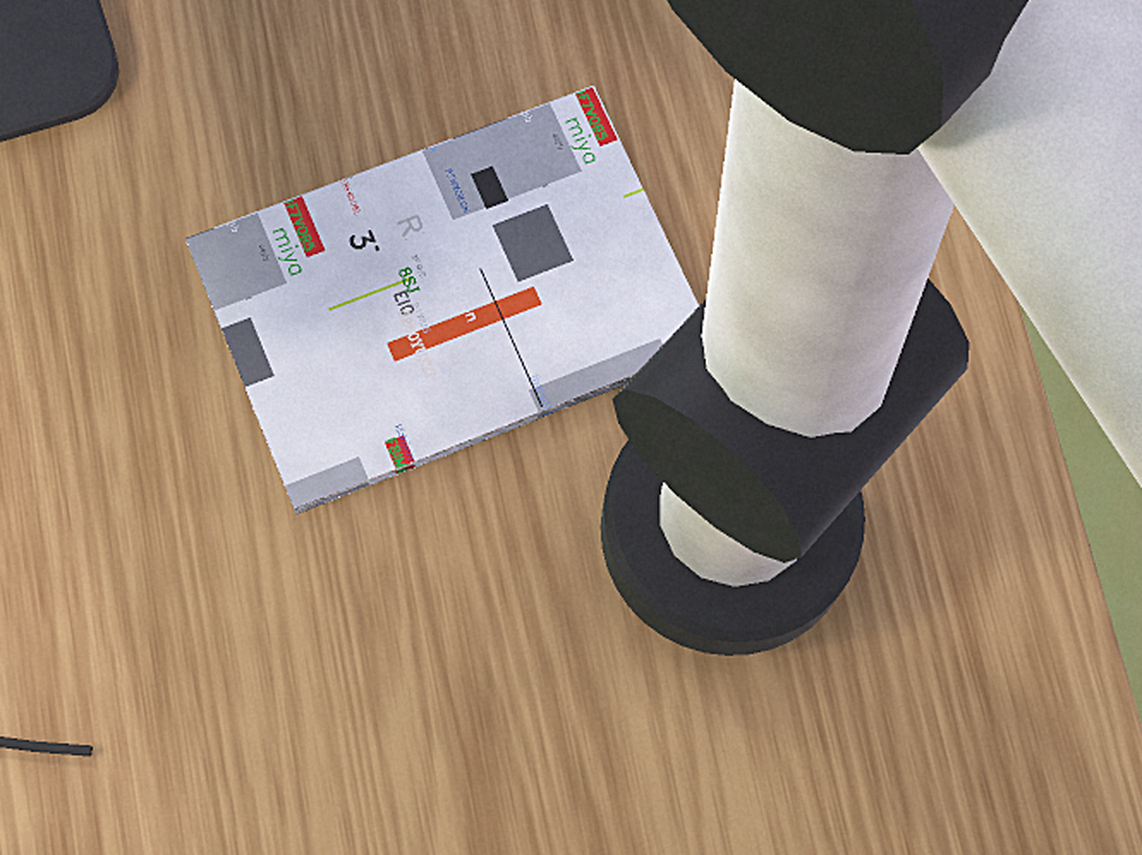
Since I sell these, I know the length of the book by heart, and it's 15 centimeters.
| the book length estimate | 15 centimeters |
